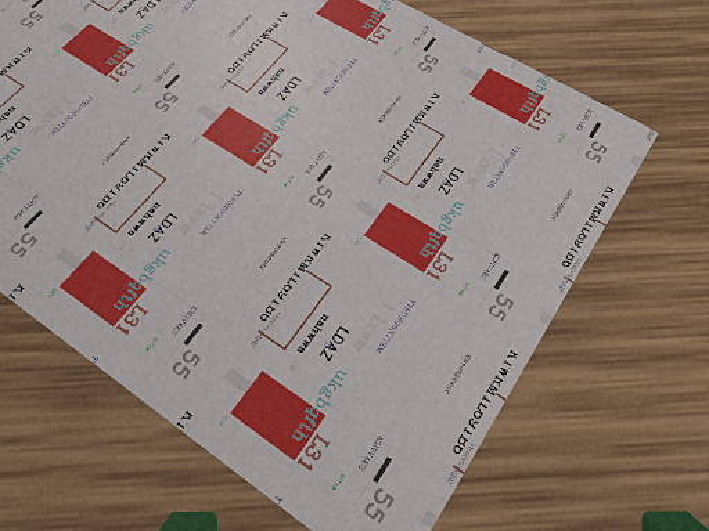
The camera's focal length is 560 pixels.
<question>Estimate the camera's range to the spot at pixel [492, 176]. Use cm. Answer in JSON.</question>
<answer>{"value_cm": 23.4}</answer>
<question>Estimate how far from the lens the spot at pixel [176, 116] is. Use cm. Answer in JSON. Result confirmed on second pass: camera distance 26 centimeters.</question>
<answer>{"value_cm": 26}</answer>
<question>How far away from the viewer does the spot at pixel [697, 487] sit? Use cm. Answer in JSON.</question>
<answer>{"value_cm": 20.1}</answer>
